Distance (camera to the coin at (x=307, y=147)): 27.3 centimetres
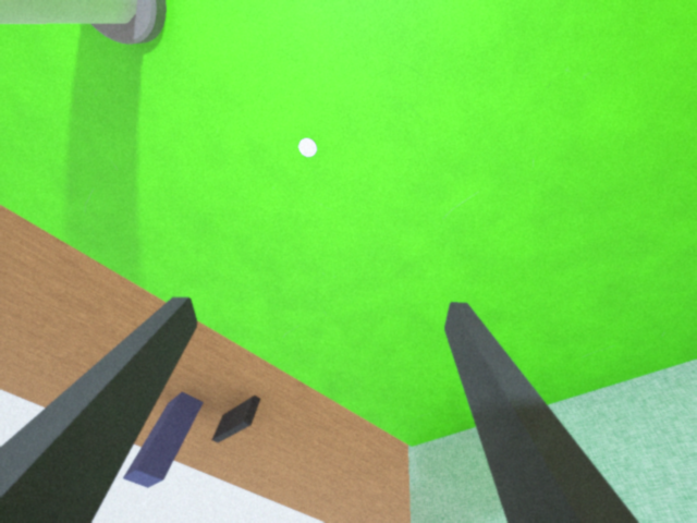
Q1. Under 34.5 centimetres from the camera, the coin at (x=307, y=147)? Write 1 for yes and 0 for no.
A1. 1

